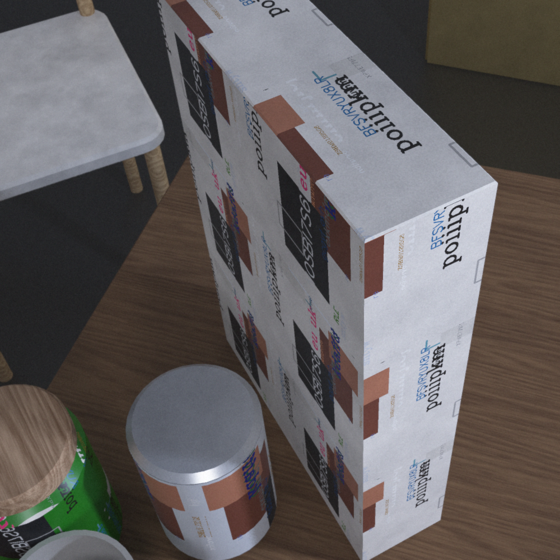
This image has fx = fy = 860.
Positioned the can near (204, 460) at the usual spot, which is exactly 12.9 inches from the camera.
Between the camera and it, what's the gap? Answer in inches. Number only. 12.9
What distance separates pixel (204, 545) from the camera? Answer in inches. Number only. 14.6
